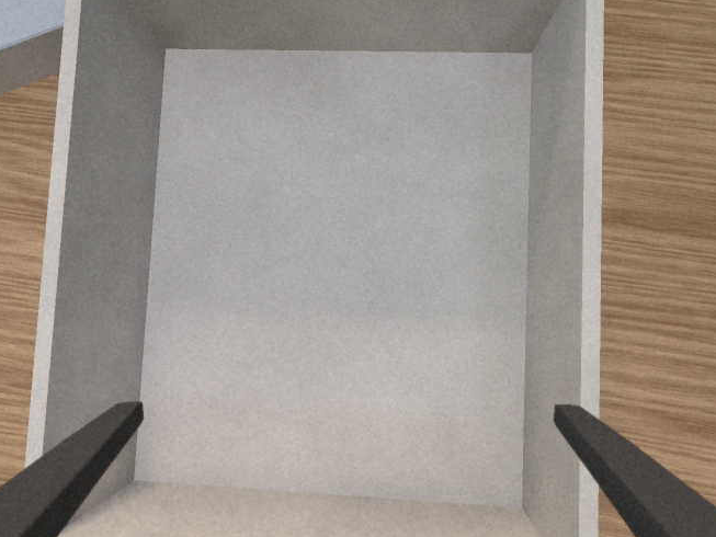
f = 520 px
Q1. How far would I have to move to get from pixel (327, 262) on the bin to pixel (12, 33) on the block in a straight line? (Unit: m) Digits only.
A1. 0.176

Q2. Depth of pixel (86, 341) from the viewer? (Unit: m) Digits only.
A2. 0.201

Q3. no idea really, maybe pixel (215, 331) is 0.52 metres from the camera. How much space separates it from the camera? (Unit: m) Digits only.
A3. 0.248

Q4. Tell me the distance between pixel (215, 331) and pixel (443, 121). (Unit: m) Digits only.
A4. 0.148

